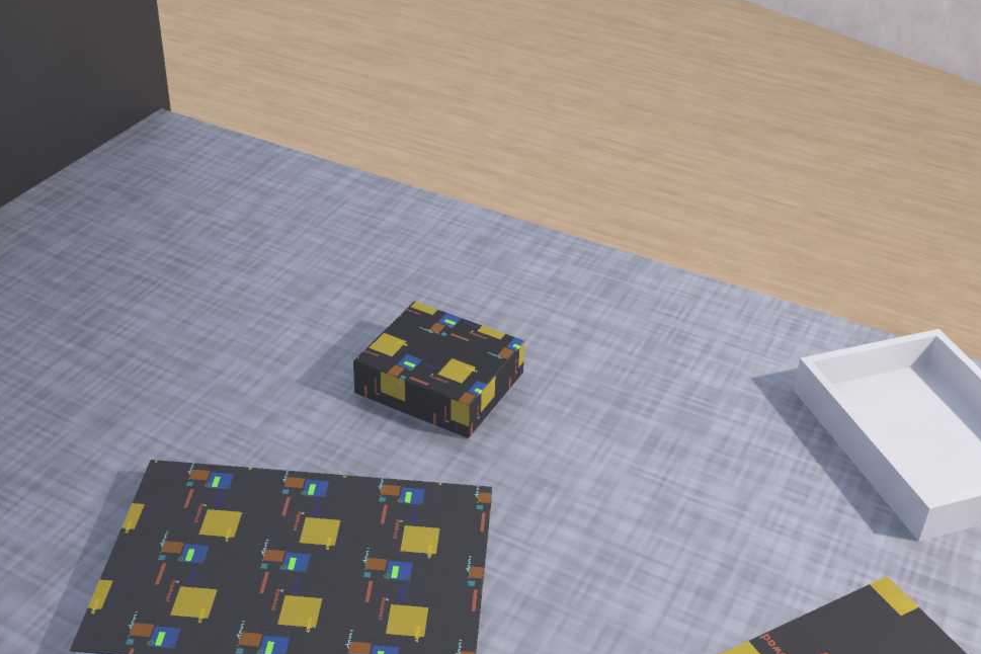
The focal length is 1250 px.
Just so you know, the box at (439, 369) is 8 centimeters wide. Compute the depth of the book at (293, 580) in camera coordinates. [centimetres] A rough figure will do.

58 centimeters.

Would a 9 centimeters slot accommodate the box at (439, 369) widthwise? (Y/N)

Y

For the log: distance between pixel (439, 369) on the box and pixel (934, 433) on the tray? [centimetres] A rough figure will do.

Straight line: 28 centimeters.

